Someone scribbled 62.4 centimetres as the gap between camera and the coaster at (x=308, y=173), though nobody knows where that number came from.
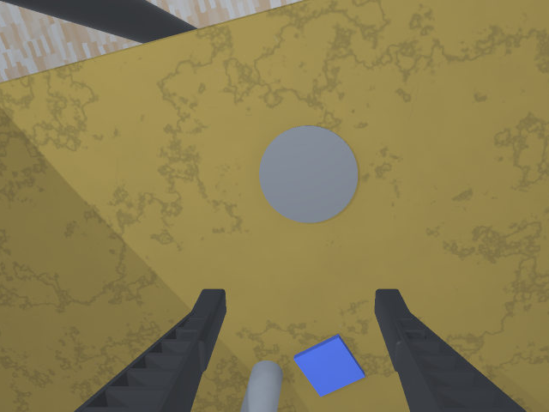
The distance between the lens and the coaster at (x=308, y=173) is 38.3 centimetres.
